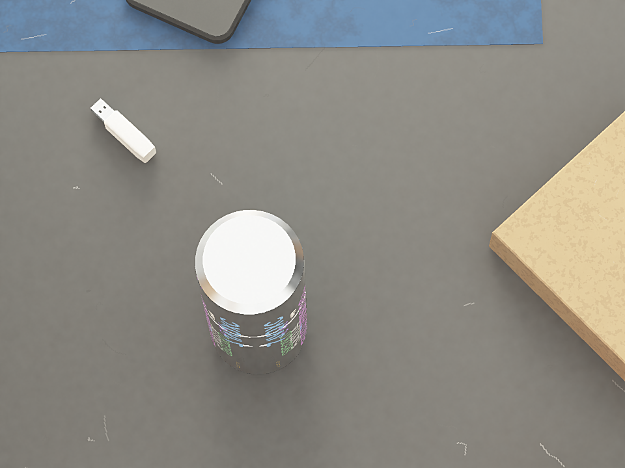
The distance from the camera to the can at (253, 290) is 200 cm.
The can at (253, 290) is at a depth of 200 cm.
